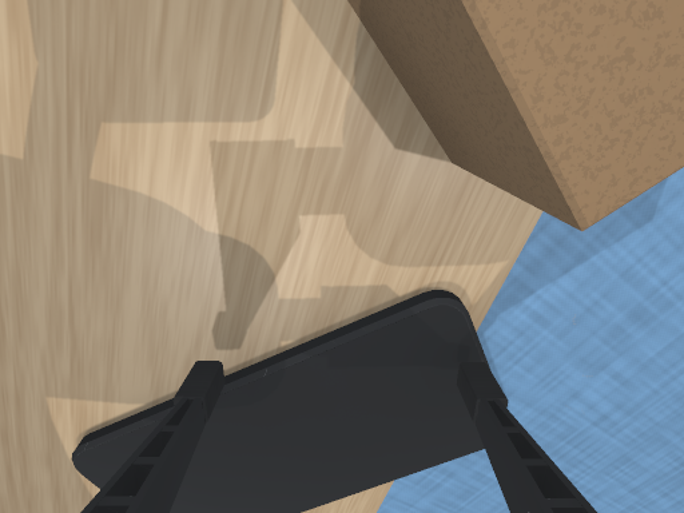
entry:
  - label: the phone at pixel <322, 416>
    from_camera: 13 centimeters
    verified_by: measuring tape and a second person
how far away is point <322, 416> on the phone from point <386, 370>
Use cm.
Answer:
approximately 3 centimeters
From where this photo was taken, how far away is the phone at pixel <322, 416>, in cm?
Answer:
13 centimeters
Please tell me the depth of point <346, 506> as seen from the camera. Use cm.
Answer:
approximately 17 centimeters
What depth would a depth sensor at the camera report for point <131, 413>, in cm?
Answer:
approximately 14 centimeters
